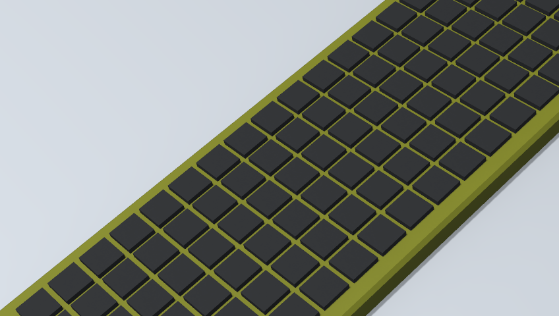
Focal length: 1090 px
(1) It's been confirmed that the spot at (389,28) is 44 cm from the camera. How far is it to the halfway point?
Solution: 22 cm.
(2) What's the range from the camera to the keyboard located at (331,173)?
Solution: 39.3 cm.
